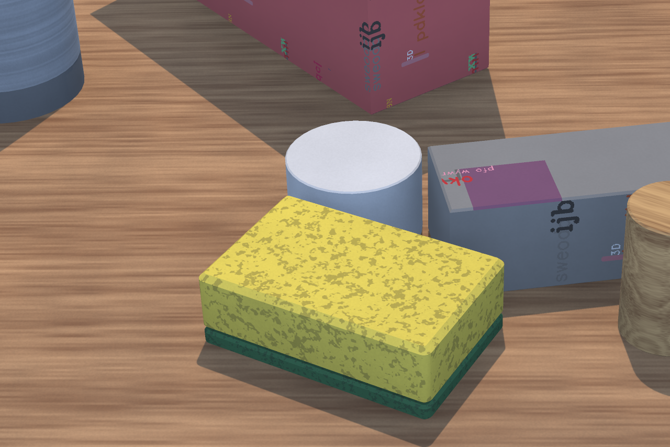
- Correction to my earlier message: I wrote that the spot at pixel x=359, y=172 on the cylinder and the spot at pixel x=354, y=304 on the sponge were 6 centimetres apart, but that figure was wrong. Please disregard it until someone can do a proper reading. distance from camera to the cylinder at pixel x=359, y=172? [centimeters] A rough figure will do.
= 55
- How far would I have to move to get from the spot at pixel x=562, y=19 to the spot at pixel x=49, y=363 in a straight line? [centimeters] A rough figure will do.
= 31
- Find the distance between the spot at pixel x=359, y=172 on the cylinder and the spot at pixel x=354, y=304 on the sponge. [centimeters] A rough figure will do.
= 7
